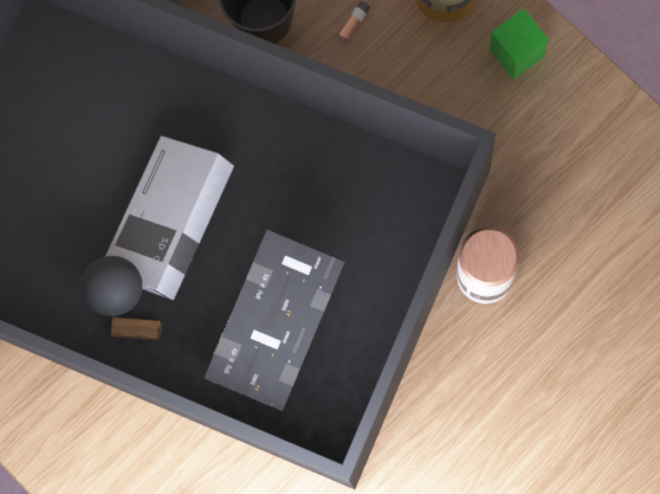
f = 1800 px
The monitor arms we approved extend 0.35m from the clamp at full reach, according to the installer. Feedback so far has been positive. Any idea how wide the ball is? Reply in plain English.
roughly 0.06m
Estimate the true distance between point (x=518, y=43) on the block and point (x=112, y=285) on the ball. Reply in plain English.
My estimate is 0.53m.
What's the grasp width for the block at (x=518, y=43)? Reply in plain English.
Somewhere near 0.06m.
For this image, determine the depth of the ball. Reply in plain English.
1.95m from the camera.
